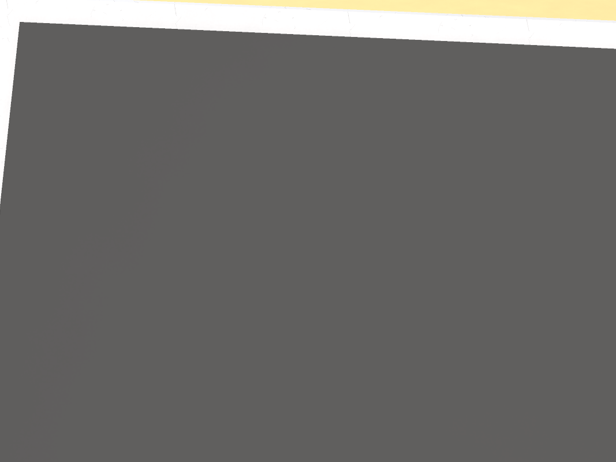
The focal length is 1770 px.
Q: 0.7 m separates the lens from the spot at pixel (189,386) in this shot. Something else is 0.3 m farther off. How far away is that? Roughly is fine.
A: 1 m
